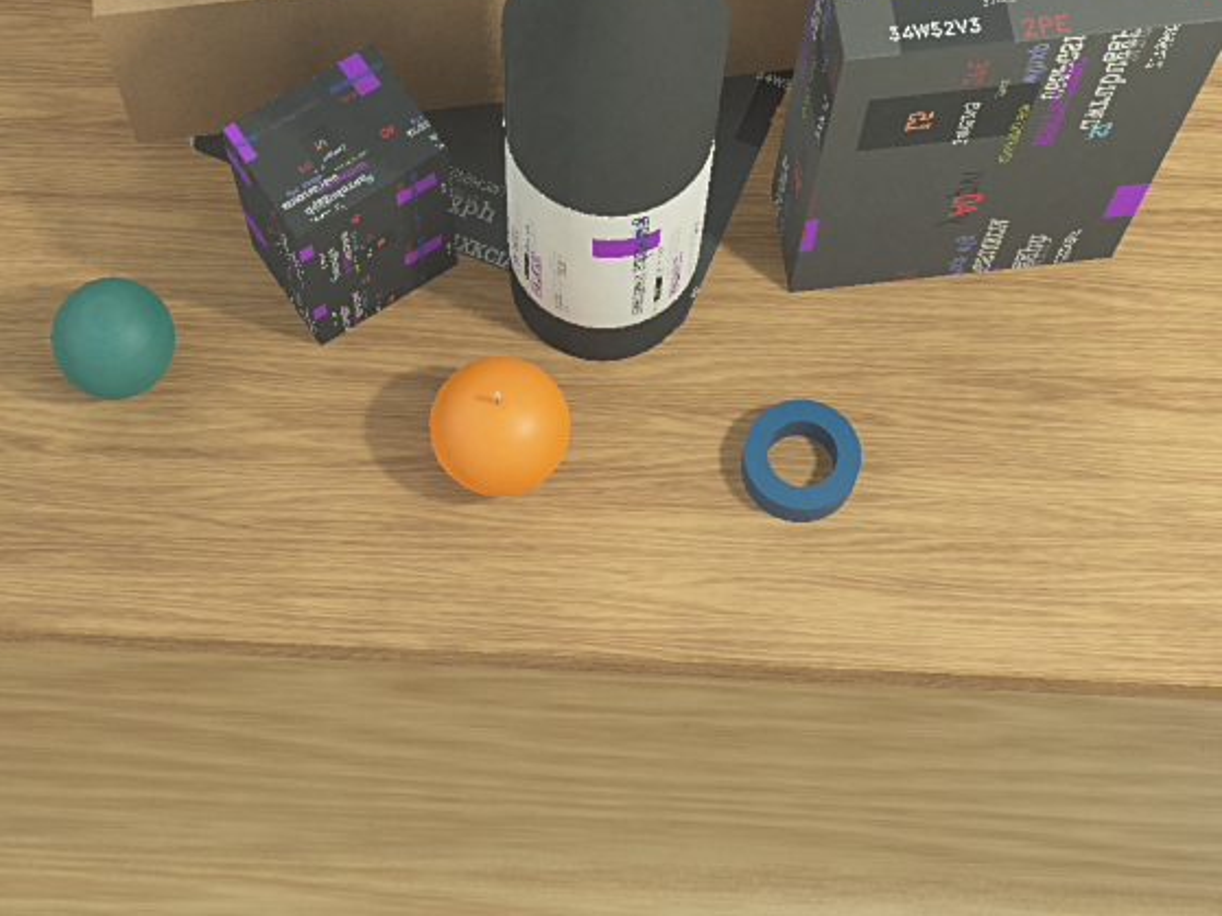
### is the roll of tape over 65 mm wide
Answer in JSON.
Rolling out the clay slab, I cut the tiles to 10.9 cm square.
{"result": false}

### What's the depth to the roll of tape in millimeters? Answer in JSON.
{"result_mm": 1075}

